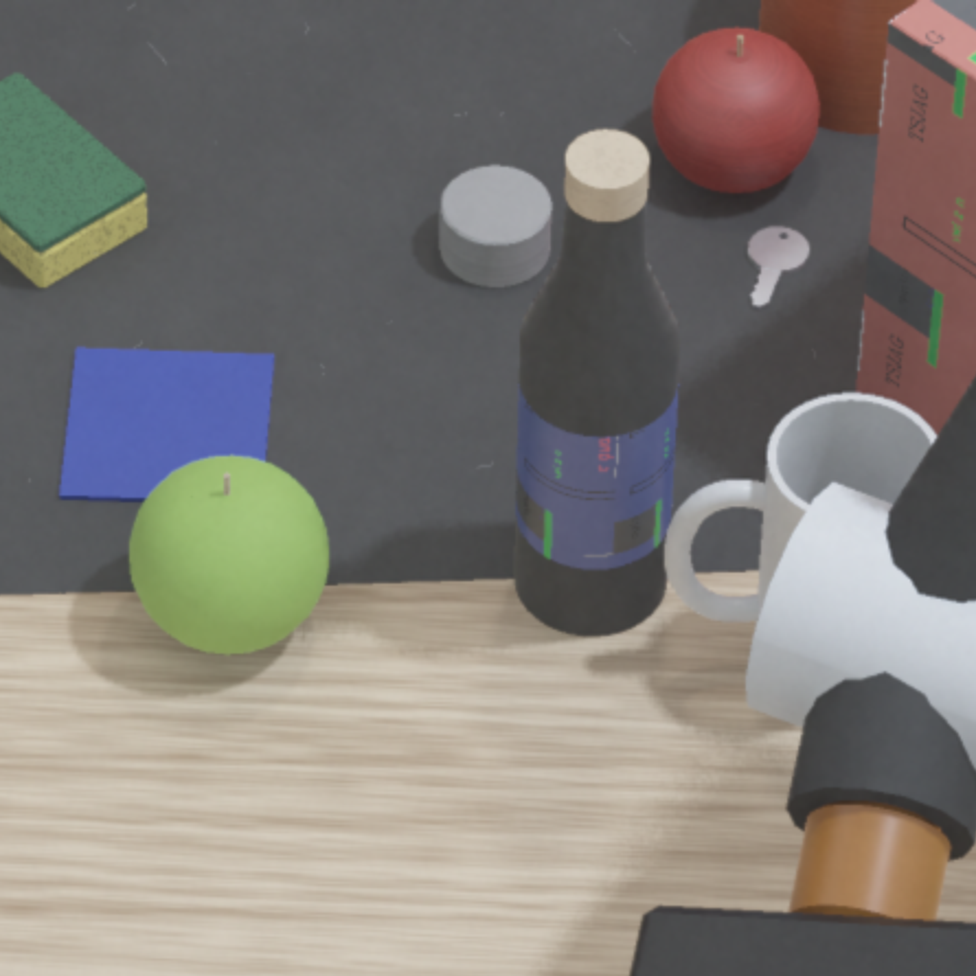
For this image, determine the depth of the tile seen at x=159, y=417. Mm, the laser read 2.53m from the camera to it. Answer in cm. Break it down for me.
Depth = 253.0 cm, as given
There's nothing to calculate: the depth is 253.0 cm.
